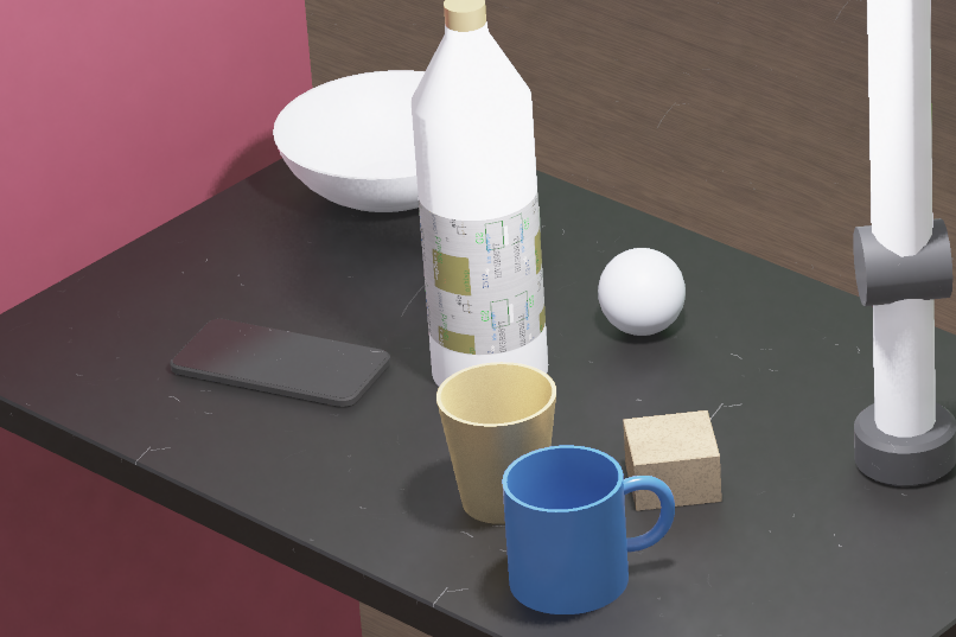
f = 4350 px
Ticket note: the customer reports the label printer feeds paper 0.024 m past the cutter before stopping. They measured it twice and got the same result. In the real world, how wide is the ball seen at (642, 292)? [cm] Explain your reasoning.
Depth ≈ 329.6 cm
Edges: (598, 291), (684, 291)
Size in the image = 684 - 598 = 86 px
Physical size = depth * size in the image / focal length = 329.6 * 86 / 4350 = 6.5 cm
